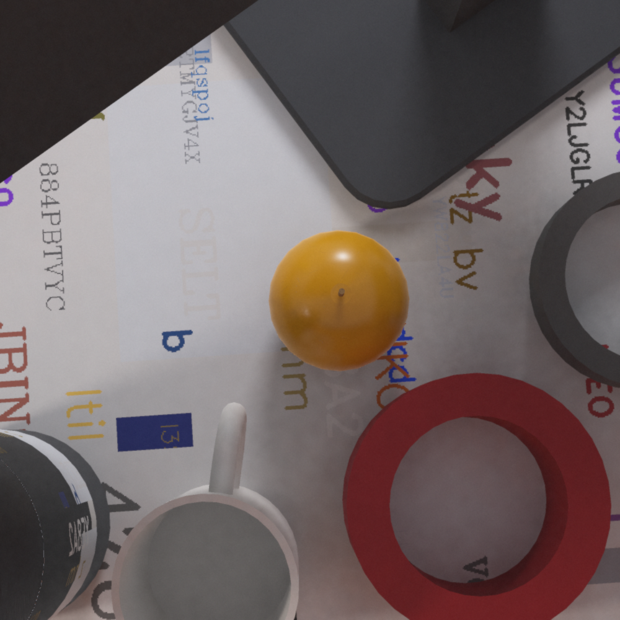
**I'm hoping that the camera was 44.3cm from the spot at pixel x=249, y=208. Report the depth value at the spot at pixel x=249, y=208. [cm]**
60.3

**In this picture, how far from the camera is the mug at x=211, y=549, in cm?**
58.4

